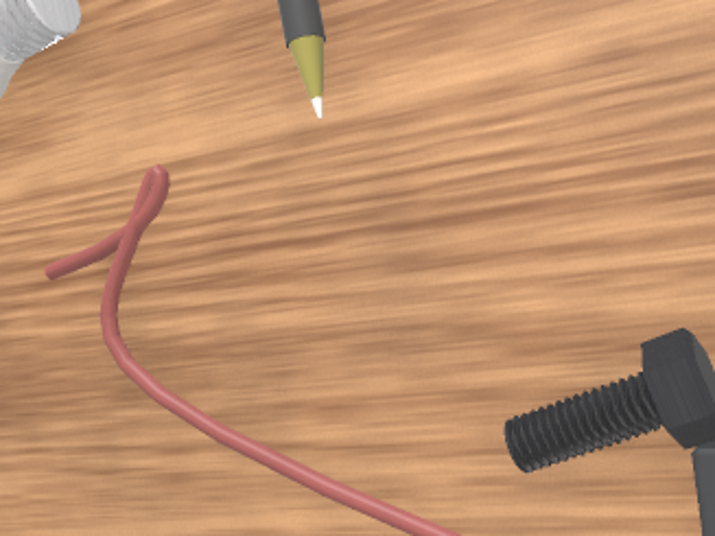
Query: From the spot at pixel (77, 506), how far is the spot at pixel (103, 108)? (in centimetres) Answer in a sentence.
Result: I'd say 14.5 centimeters.
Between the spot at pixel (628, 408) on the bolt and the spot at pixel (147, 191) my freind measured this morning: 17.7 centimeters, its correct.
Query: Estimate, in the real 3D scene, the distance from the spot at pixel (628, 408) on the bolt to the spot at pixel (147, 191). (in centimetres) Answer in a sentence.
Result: It comes to 17.7 centimeters.
